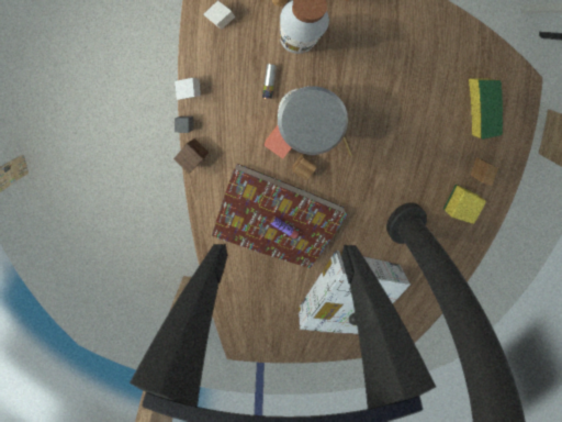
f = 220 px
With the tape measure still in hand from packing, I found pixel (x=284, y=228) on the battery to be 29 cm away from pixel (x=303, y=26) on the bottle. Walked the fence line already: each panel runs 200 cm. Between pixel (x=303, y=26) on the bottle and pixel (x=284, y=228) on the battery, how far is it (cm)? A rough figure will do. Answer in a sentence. A string stretched from pixel (x=284, y=228) on the battery to pixel (x=303, y=26) on the bottle would measure 29 cm.
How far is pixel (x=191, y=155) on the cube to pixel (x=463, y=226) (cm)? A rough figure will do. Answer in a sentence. The 3D distance between pixel (x=191, y=155) on the cube and pixel (x=463, y=226) comes to 62 cm.
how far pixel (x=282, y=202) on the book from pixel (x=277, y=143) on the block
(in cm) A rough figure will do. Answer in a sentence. Between pixel (x=282, y=202) on the book and pixel (x=277, y=143) on the block, the distance is 10 cm.
